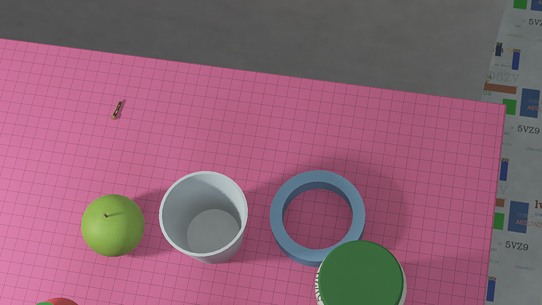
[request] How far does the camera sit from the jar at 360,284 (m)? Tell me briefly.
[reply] 0.964m from the camera.
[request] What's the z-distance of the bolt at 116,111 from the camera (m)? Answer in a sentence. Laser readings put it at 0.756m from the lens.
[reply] The camera is 0.756m from the bolt at 116,111.
